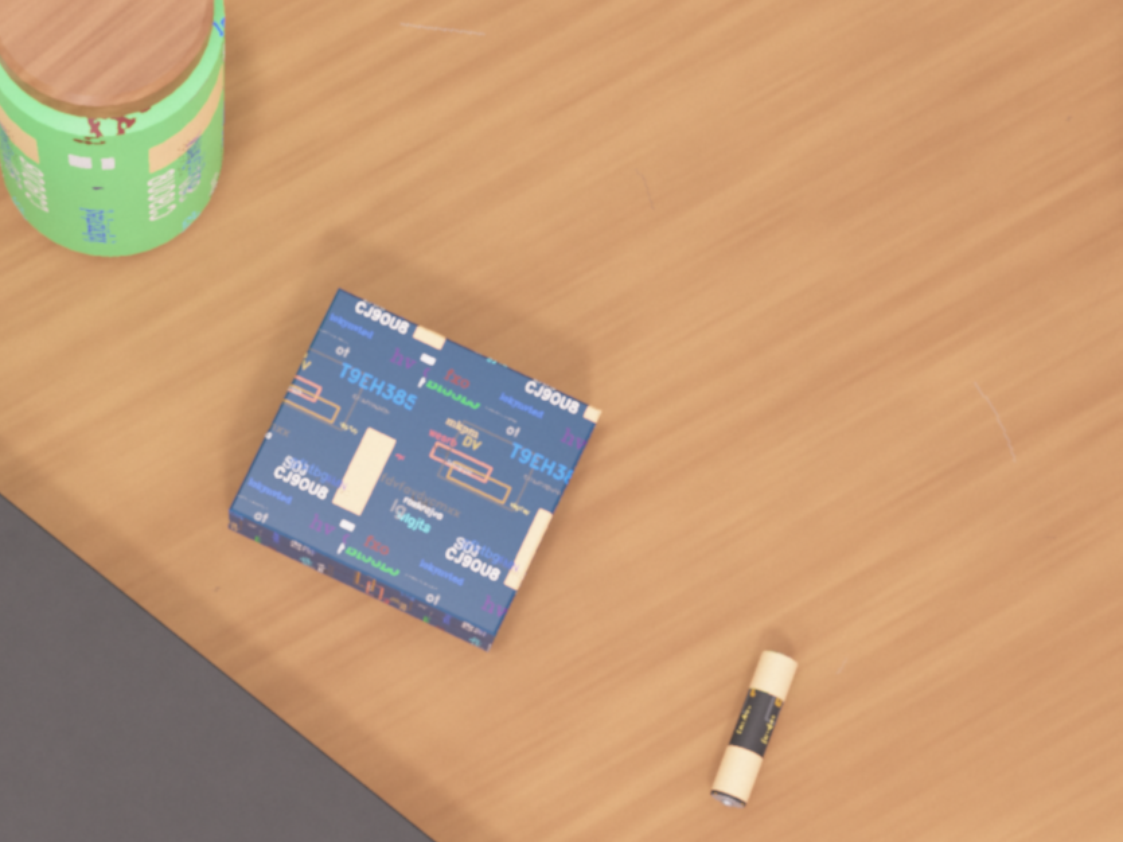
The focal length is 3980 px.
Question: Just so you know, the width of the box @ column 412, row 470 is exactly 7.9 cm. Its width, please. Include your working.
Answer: Real size = 7.9 cm, as given
There's nothing to calculate: the width is 7.9 cm.
